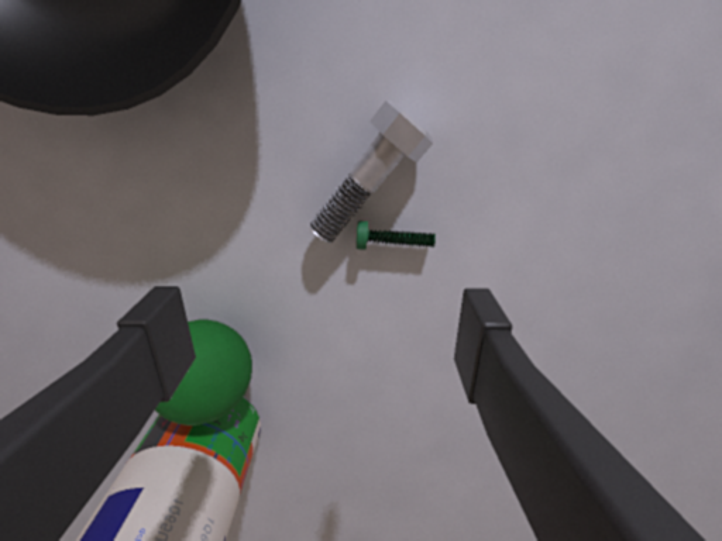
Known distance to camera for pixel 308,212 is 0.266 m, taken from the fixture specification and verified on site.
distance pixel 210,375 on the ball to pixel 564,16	0.305 m.
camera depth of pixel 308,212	0.266 m.
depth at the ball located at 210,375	0.249 m.
